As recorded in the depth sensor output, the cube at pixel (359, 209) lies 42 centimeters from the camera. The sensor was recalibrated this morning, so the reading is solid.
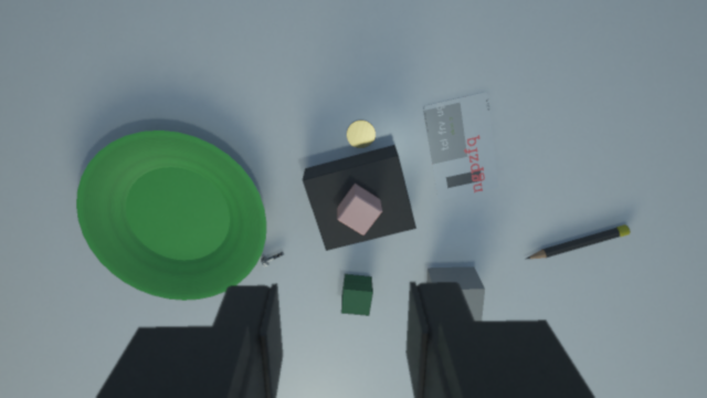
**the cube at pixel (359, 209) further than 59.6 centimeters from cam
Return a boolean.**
False

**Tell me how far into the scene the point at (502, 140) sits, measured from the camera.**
46.4 centimeters

